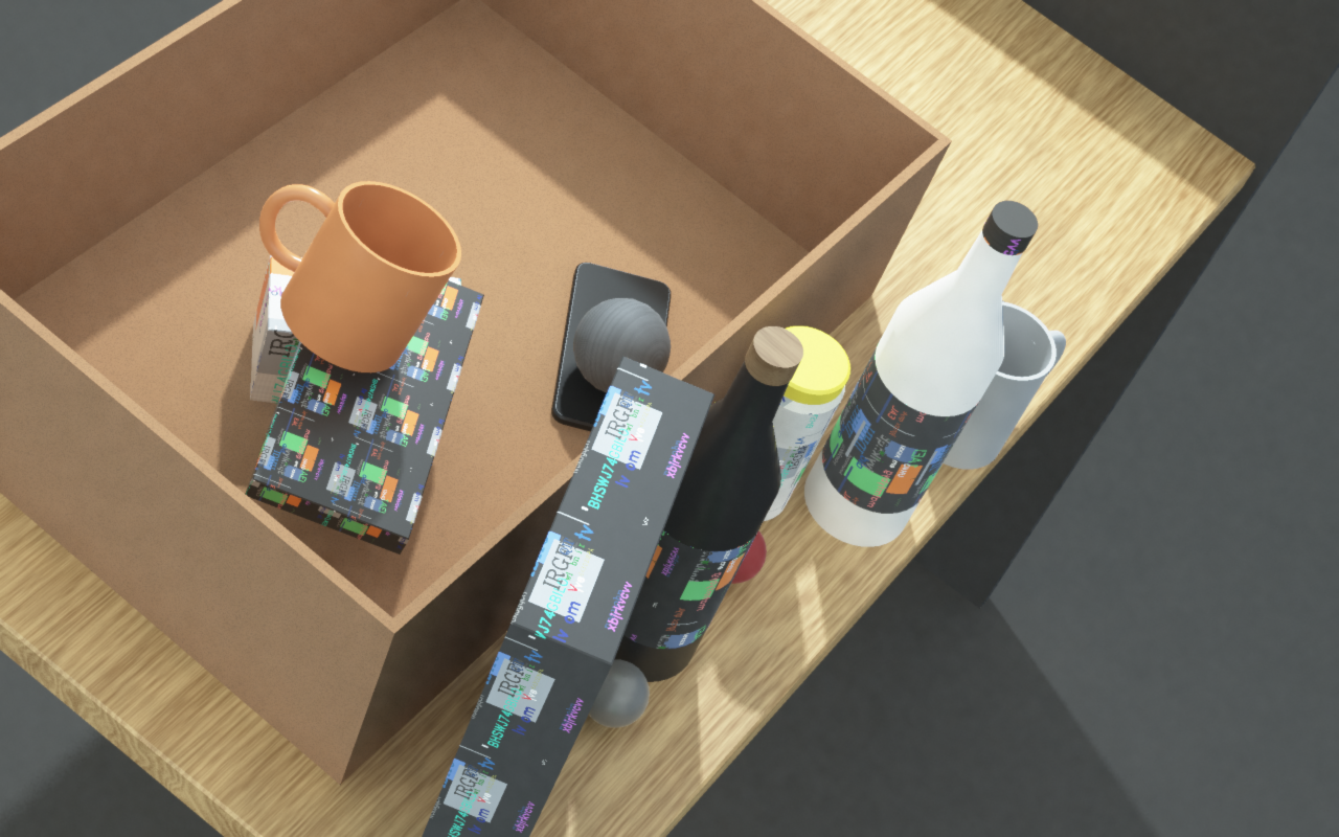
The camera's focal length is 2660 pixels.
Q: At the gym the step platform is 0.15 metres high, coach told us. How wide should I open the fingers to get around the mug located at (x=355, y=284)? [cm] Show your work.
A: Distance: about 163.2 cm
Edges: (262, 209), (426, 313)
Span in the image = sqrt((426 - 262)^2 + (313 - 209)^2) = 194 px
Physical span = distance * span in the image / focal length = 163.2 * 194 / 2660 = 11.9 cm
